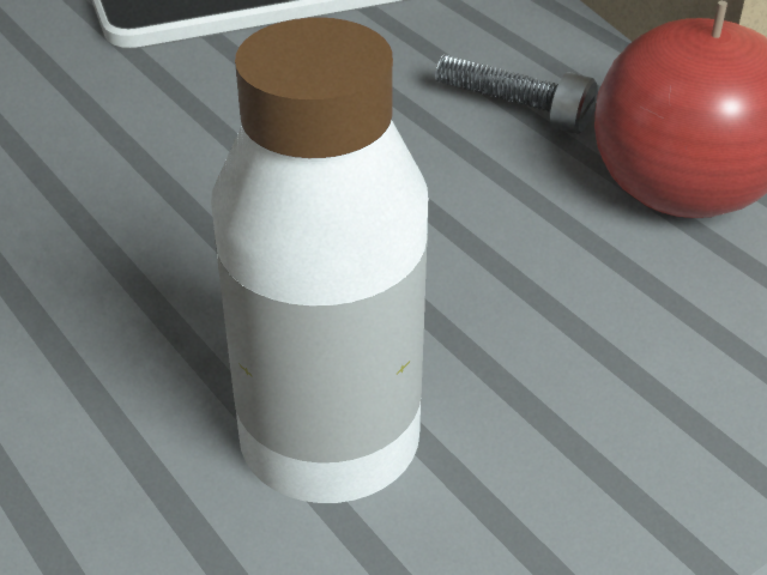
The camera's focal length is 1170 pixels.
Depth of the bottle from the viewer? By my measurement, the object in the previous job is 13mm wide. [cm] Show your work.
Physical size ≈ 4.3 cm
Edge pixels: (217, 259), (426, 259)
Apparent size = 426 − 217 = 209 px
Depth = focal length × physical size ÷ apparent size = 1170 × 4.3 ÷ 209 = 24.1 cm
